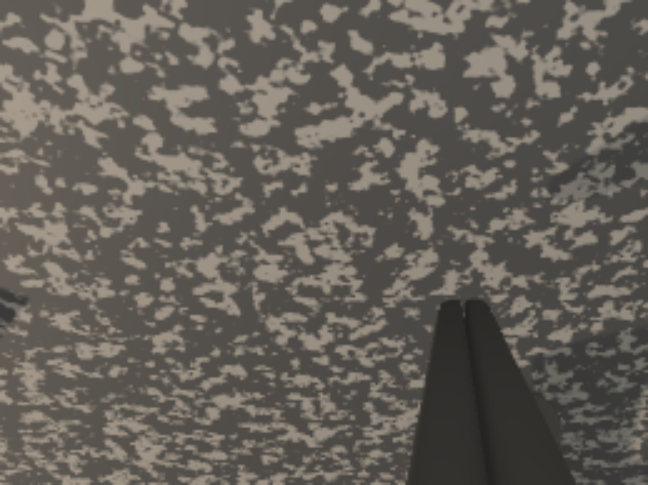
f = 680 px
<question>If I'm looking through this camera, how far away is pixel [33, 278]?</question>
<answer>~16.4 centimeters</answer>
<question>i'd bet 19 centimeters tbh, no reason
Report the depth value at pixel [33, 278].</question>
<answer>~16.4 centimeters</answer>
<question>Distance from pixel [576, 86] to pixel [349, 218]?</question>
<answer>~5.4 centimeters</answer>
